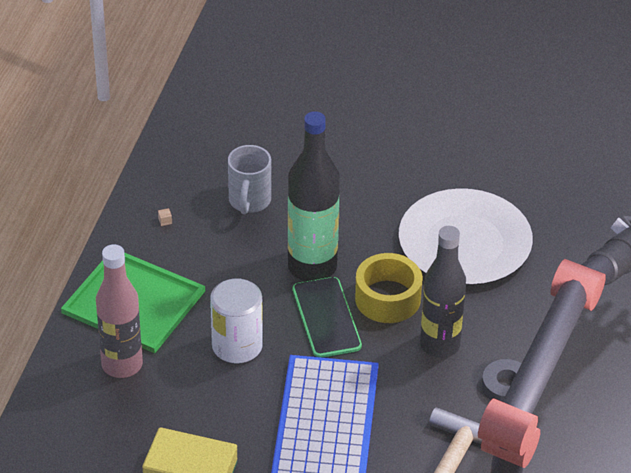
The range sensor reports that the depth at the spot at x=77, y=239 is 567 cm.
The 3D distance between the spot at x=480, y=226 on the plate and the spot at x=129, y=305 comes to 80 cm.
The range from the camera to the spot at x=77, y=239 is 567 cm.
